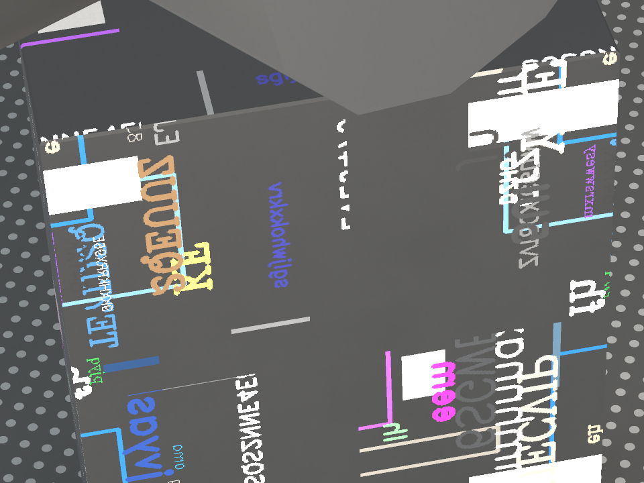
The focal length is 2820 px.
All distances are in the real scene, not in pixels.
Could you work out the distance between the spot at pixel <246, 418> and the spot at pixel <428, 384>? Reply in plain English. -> About 0.056 meters, straight-line.
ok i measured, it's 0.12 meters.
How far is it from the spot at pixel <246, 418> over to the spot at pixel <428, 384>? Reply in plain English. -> Straight line: 0.12 meters.
